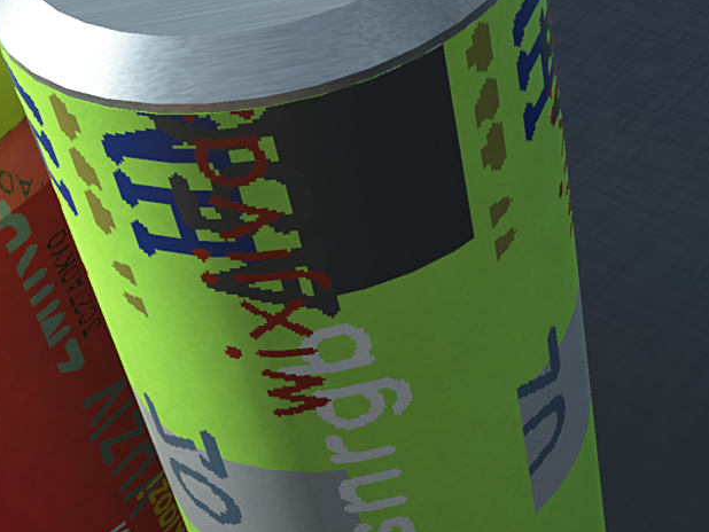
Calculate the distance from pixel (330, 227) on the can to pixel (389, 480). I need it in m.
0.035 metres
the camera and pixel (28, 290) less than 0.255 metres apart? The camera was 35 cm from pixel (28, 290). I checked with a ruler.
no
